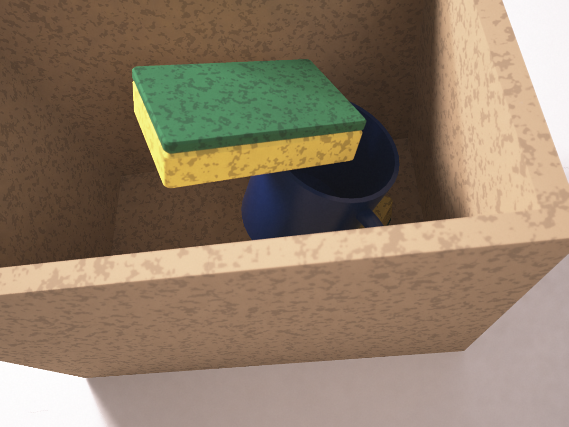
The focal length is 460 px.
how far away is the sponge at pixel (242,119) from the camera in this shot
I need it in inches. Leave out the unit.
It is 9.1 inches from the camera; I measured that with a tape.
9.1
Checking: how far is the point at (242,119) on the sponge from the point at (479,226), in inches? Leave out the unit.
4.9
